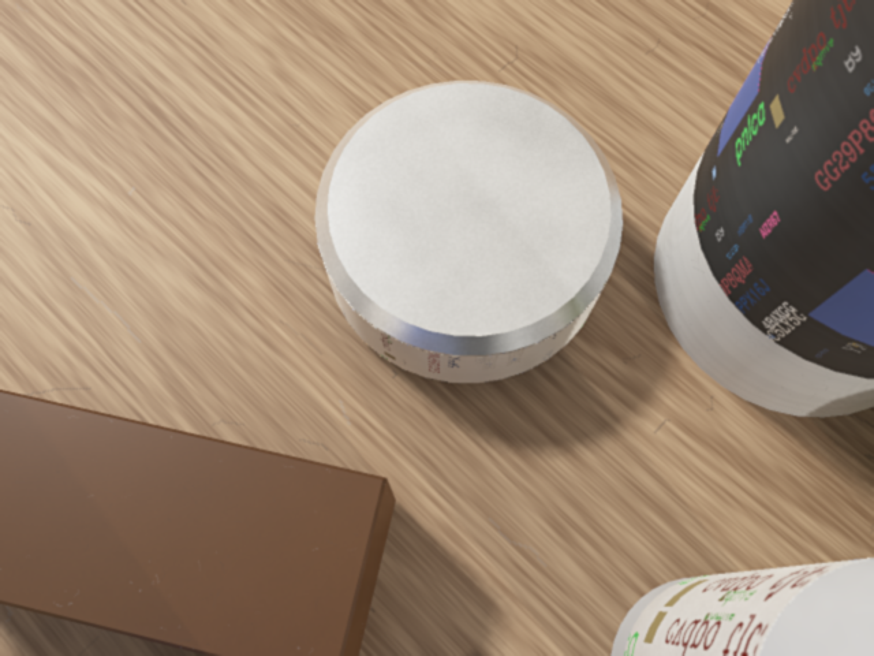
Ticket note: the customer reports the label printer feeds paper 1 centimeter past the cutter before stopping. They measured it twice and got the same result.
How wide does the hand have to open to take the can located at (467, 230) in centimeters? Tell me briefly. Measured across, the can located at (467, 230) comes to 8.3 centimeters.
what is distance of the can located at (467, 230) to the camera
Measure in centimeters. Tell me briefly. The camera sees the can located at (467, 230) at a depth of 21 centimeters.
